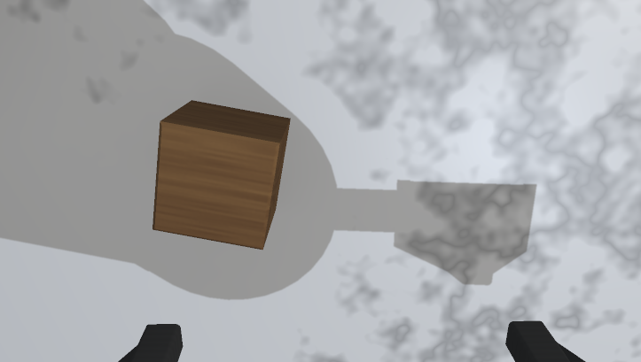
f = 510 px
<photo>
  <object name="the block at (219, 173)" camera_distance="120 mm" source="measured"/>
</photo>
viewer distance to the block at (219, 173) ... 120 mm.
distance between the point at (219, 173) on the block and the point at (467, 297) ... 90 mm.
